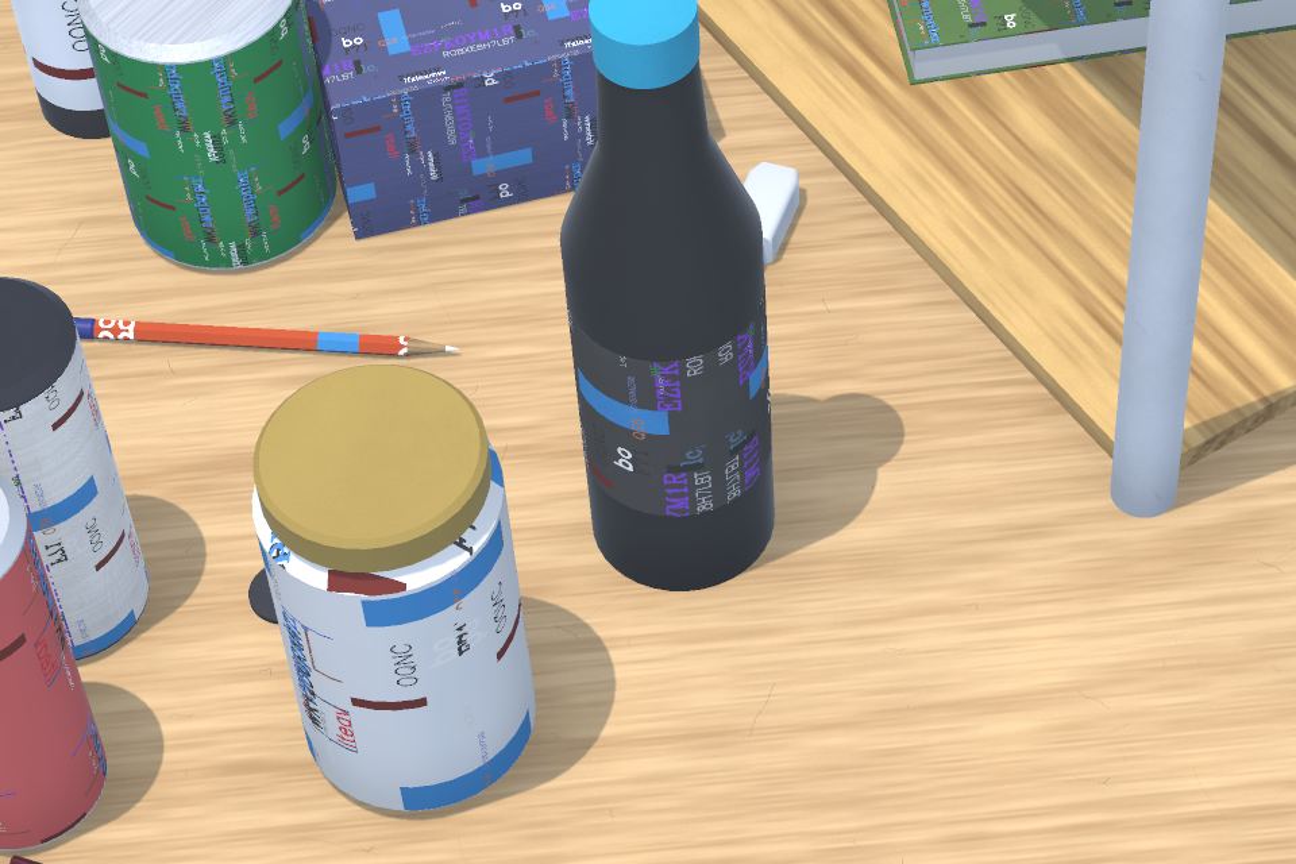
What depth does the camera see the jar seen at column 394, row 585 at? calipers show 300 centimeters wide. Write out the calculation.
300 centimeters can't be right, so I'll go by the picture.
Real size ≈ 7.1 cm
Edge pixels: (276, 616), (515, 558)
Size in pixels = √((515 − 276)² + (616 − 558)²) = 246 px
Focal length ≈ 3370 px
Depth = focal length × real size / size in pixels = 3370 × 7.1 / 246 = 97.3 cm
